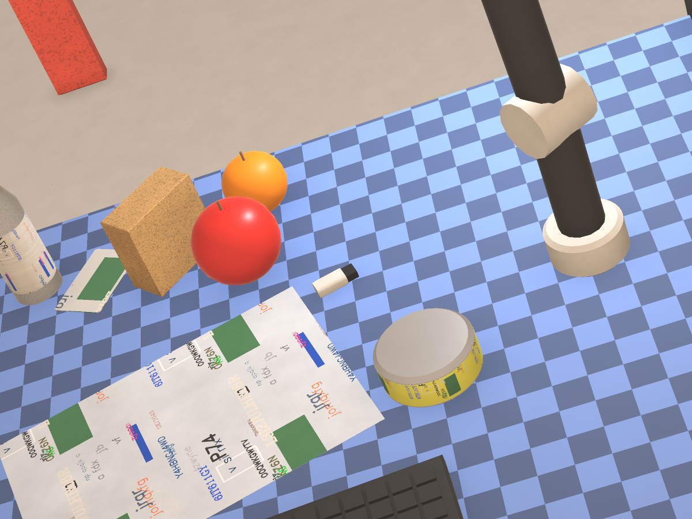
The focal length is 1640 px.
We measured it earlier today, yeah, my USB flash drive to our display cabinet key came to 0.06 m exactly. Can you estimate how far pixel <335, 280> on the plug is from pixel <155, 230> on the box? 0.18 m
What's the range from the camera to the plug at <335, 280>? 1.45 m
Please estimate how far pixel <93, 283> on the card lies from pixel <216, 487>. 0.34 m
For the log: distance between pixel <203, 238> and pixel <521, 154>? 0.3 m
